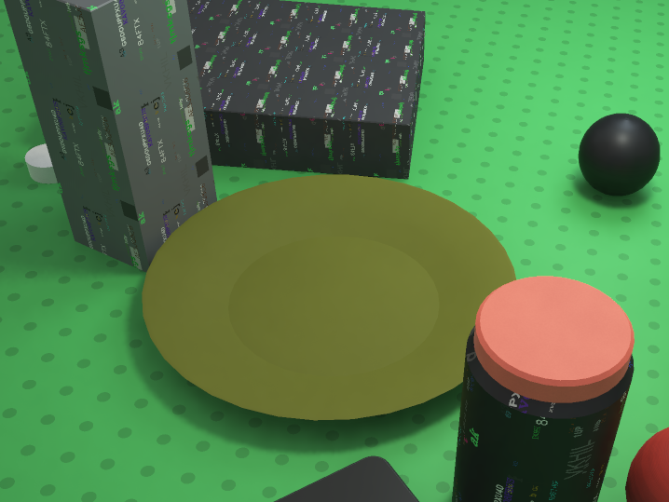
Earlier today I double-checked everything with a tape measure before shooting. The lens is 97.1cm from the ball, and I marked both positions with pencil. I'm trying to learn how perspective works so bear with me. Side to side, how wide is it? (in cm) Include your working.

Distance from the camera = 97.1 cm, as given
Edges: (579, 154), (660, 154)
Apparent size = 660 - 579 = 81 px
Focal length ≈ 920 px
Actual size = distance from the camera · apparent size / focal length = 97.1 · 81 / 920 = 8.5 cm
